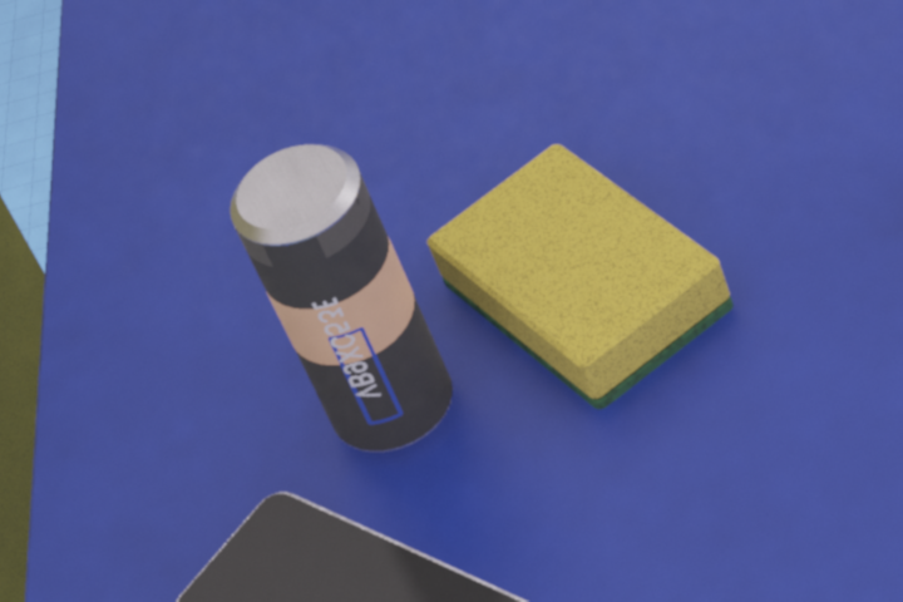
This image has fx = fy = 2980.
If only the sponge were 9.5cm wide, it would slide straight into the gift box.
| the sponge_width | 7.8cm |
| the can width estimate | 5.2cm |
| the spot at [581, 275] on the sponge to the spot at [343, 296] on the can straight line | 11.5cm |
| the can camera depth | 115.7cm |
